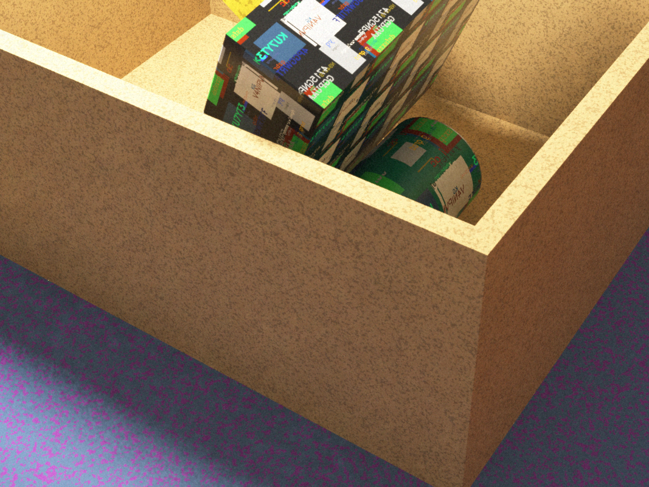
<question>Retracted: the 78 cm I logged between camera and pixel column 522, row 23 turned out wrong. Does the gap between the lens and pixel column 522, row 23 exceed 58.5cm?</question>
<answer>Yes</answer>
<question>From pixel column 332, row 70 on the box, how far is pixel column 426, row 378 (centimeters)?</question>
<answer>That's roughly 14.6cm.</answer>
